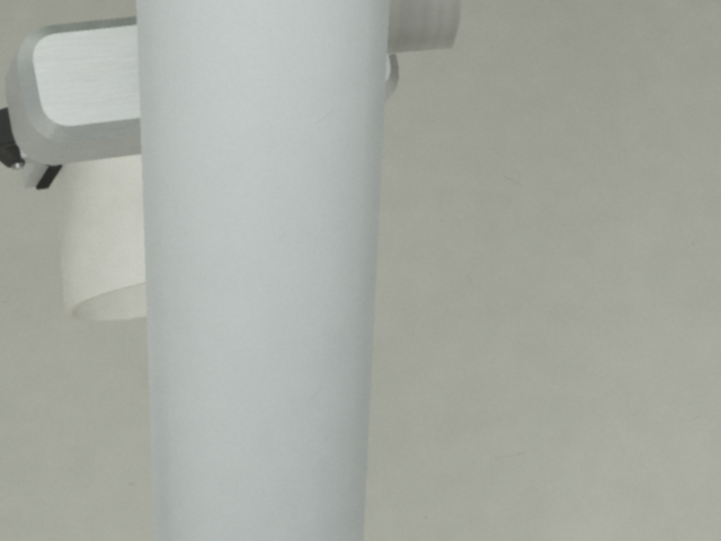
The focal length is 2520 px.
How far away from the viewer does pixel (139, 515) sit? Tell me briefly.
Pixel (139, 515) sits about 120.7 cm away.
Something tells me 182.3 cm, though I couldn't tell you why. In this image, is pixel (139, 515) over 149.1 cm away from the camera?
No.
